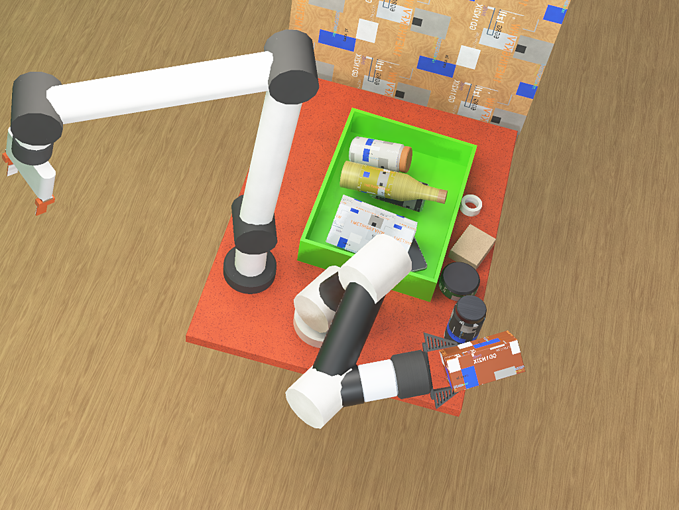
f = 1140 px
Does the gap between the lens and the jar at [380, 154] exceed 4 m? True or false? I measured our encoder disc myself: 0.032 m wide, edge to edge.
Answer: False
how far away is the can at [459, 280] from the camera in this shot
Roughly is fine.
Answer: 2.4 m
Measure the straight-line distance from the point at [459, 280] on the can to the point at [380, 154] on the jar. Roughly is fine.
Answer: 0.3 m
